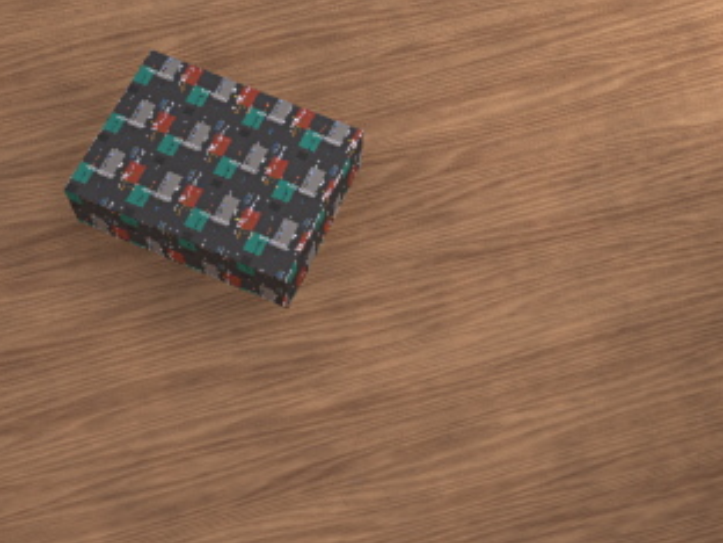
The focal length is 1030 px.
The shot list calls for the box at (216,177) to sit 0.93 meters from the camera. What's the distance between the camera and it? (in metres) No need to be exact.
0.89 meters.
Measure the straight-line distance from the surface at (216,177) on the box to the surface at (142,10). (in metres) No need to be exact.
0.25 meters.
